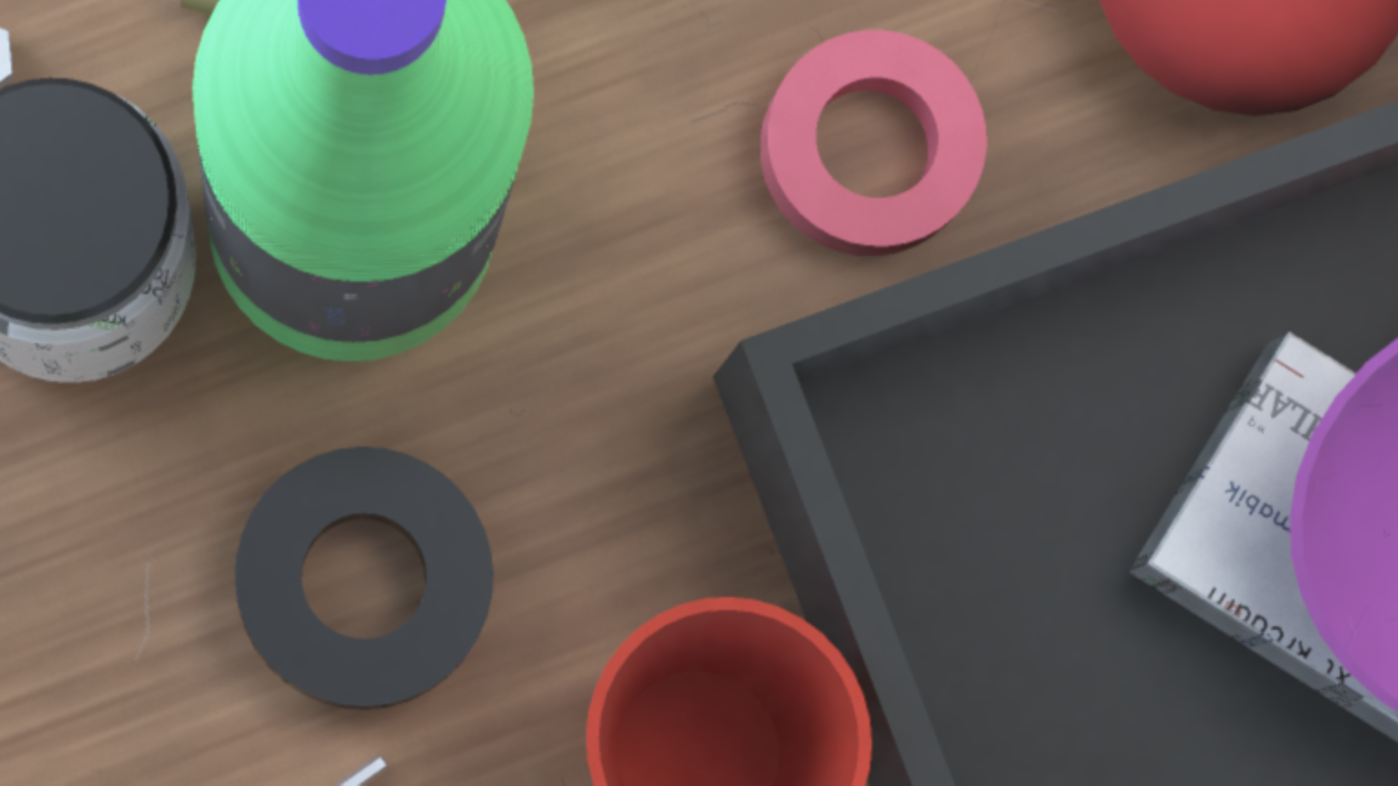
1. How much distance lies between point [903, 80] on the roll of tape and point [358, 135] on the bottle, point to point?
Estimated: 26 cm.
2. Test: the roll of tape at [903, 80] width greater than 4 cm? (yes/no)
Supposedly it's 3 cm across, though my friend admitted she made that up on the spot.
yes
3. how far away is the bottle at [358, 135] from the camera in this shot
Roughly 95 cm.
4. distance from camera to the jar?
Depth: 108 cm.
